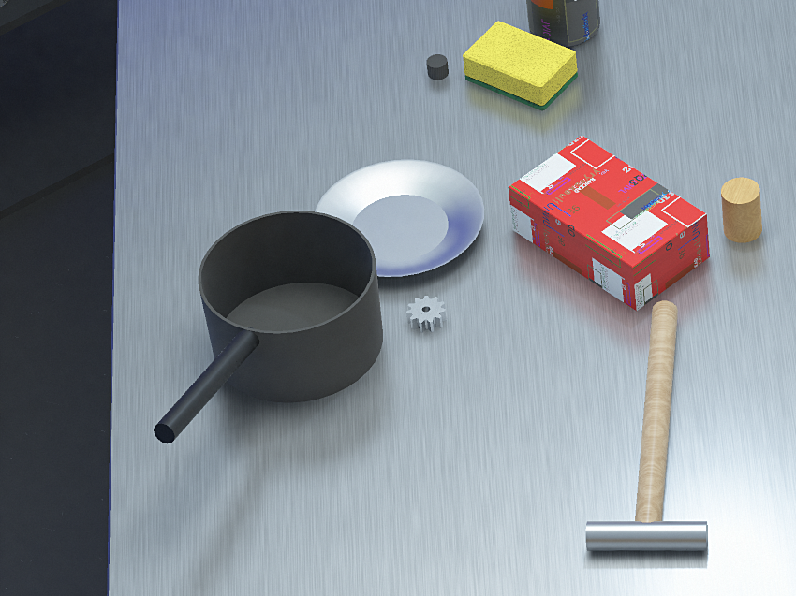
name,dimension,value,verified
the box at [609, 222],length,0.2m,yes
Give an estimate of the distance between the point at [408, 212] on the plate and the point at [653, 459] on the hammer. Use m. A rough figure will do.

0.5m

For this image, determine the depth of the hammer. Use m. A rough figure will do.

4.6m

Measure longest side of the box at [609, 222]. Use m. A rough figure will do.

0.2m

